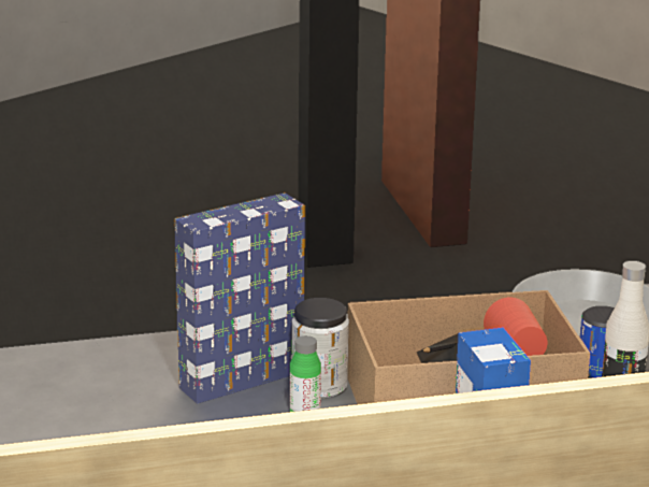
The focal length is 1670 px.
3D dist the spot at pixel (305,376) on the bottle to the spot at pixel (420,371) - 17cm
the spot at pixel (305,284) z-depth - 444cm
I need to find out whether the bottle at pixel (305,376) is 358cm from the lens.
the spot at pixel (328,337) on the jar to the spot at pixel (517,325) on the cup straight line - 27cm
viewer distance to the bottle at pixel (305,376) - 230cm
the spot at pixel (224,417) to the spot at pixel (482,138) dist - 325cm
